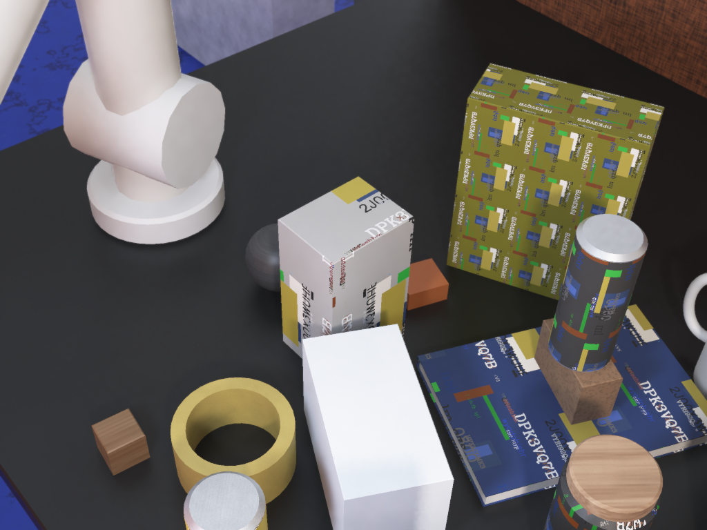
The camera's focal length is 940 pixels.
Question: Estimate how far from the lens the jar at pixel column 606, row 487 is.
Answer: 624 mm

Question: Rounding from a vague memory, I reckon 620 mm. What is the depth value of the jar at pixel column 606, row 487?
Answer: 624 mm

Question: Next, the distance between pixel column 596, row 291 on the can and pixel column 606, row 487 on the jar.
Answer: 154 mm

